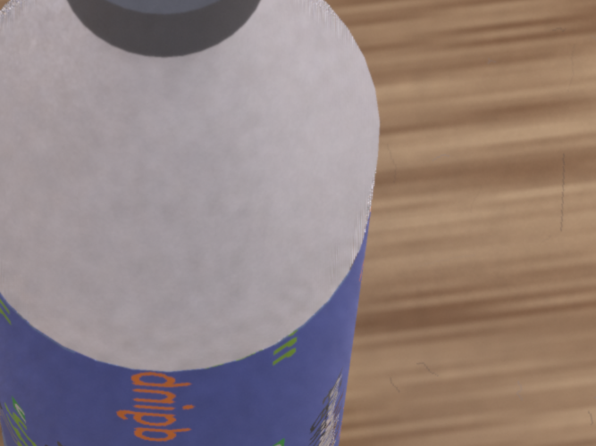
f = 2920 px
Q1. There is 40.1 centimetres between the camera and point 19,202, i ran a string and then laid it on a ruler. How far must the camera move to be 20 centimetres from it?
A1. 20.1 centimetres

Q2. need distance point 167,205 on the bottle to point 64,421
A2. 7.4 centimetres

